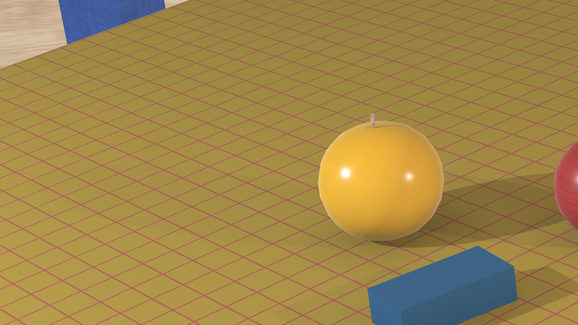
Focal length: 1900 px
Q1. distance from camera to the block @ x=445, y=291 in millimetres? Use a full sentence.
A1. The z-distance from the camera to the block @ x=445, y=291 is 1153 millimetres.

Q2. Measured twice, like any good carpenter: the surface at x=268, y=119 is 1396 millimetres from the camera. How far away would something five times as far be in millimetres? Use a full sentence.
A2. That comes to 6980 millimetres.

